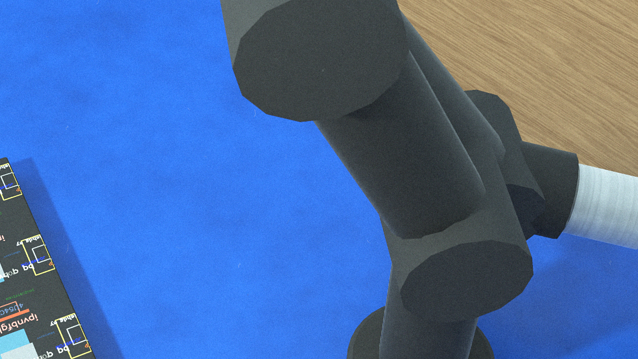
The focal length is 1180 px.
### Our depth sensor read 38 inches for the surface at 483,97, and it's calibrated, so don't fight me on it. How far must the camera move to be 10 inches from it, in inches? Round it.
28 inches.

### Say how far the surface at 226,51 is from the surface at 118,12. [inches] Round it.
5 inches.

